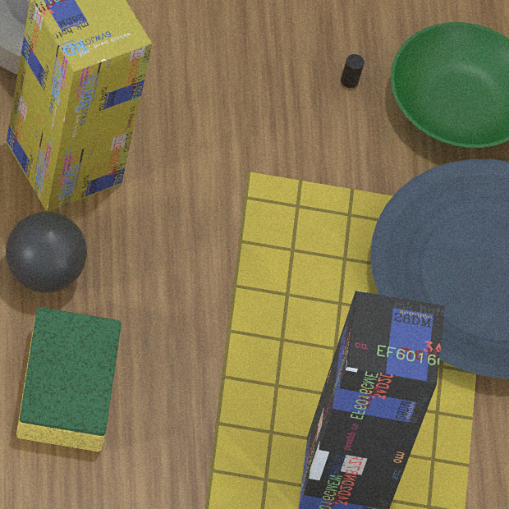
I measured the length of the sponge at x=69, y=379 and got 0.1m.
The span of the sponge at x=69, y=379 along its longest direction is 0.1m.
